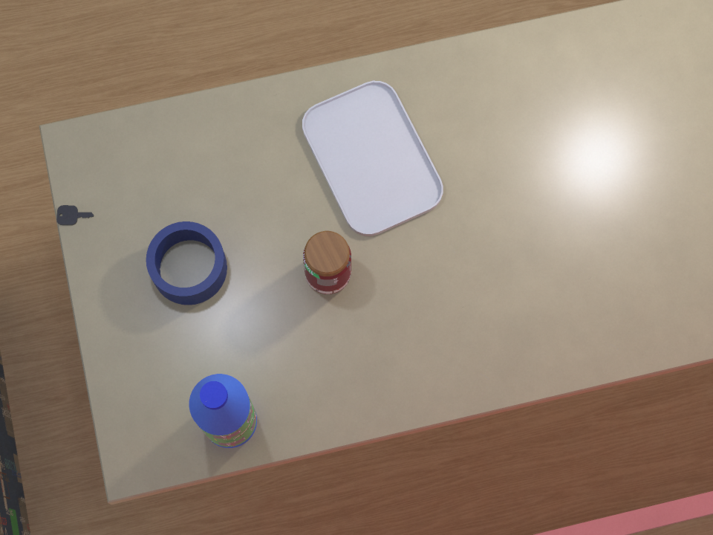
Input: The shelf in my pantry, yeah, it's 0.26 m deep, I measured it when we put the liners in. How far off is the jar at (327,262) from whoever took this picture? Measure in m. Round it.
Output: 1.5 m
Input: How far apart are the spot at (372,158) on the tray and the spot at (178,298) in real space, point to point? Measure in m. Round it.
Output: 0.3 m
